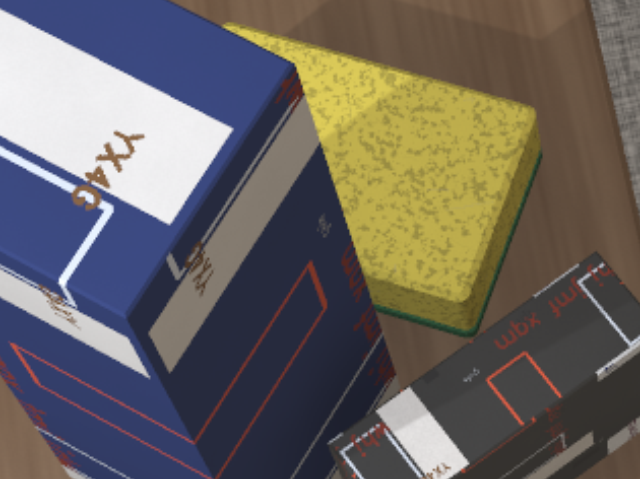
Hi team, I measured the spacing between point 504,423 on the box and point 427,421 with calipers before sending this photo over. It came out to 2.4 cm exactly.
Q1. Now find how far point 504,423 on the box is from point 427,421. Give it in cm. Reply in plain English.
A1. The Euclidean distance from point 504,423 on the box to point 427,421 measures 2.4 cm.

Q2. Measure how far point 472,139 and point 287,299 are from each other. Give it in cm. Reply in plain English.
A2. Measured in 3D, the distance from point 472,139 to point 287,299 is 15.9 cm.

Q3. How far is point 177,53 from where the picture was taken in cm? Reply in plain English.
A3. The distance between the lens and point 177,53 is 78.5 cm.

